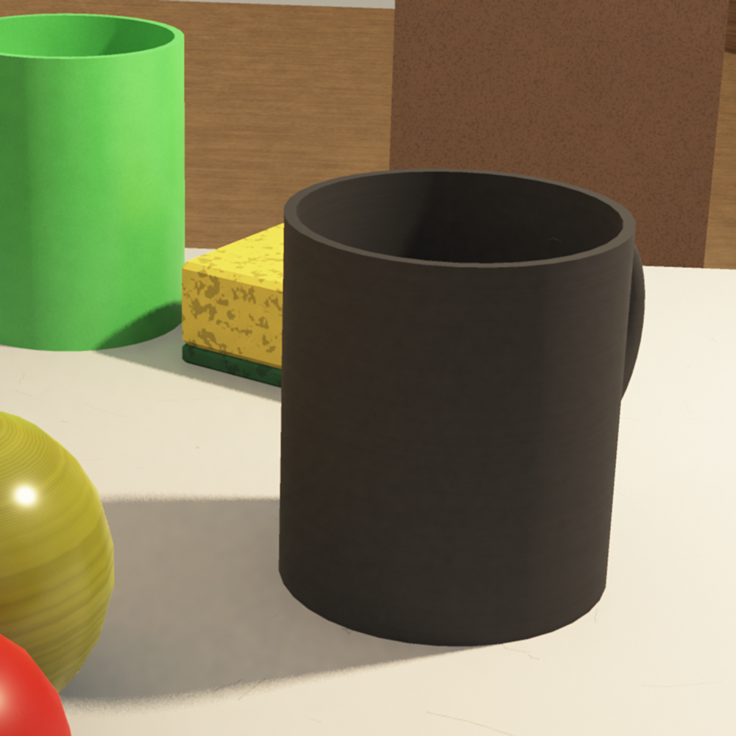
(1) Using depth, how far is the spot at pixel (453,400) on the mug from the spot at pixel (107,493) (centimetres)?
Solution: about 13.7 centimeters
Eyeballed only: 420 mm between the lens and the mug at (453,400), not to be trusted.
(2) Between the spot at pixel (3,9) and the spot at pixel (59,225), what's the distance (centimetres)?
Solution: about 421.6 centimeters
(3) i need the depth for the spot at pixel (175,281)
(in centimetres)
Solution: about 65.2 centimeters
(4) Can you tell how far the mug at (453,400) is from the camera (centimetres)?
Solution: about 43.1 centimeters
